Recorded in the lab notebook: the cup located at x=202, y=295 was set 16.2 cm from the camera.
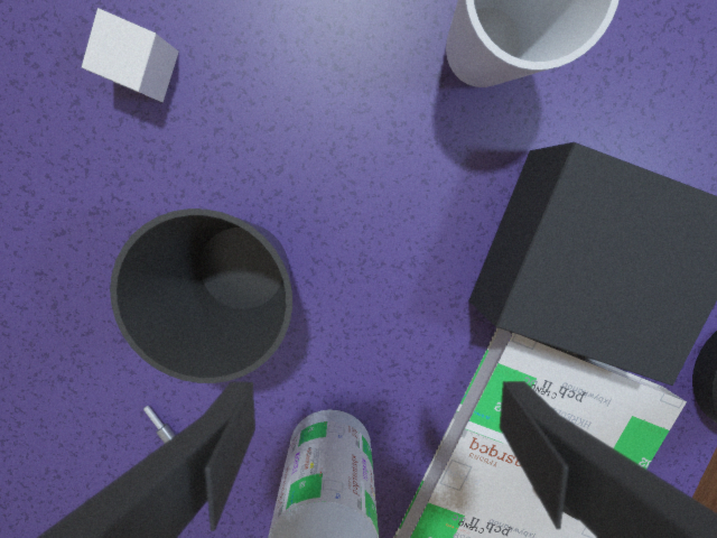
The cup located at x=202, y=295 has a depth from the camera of 16.2 cm.
